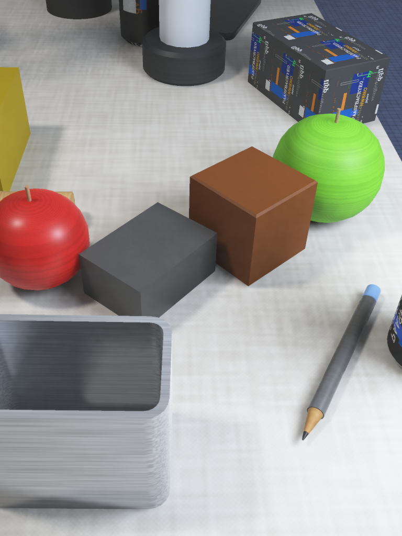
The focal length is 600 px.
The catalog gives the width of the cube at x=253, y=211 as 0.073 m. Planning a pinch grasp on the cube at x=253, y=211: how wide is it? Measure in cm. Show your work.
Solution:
Physical span ≈ 7.3 cm (from the question)
There's nothing to calculate: the width is 7.3 cm.
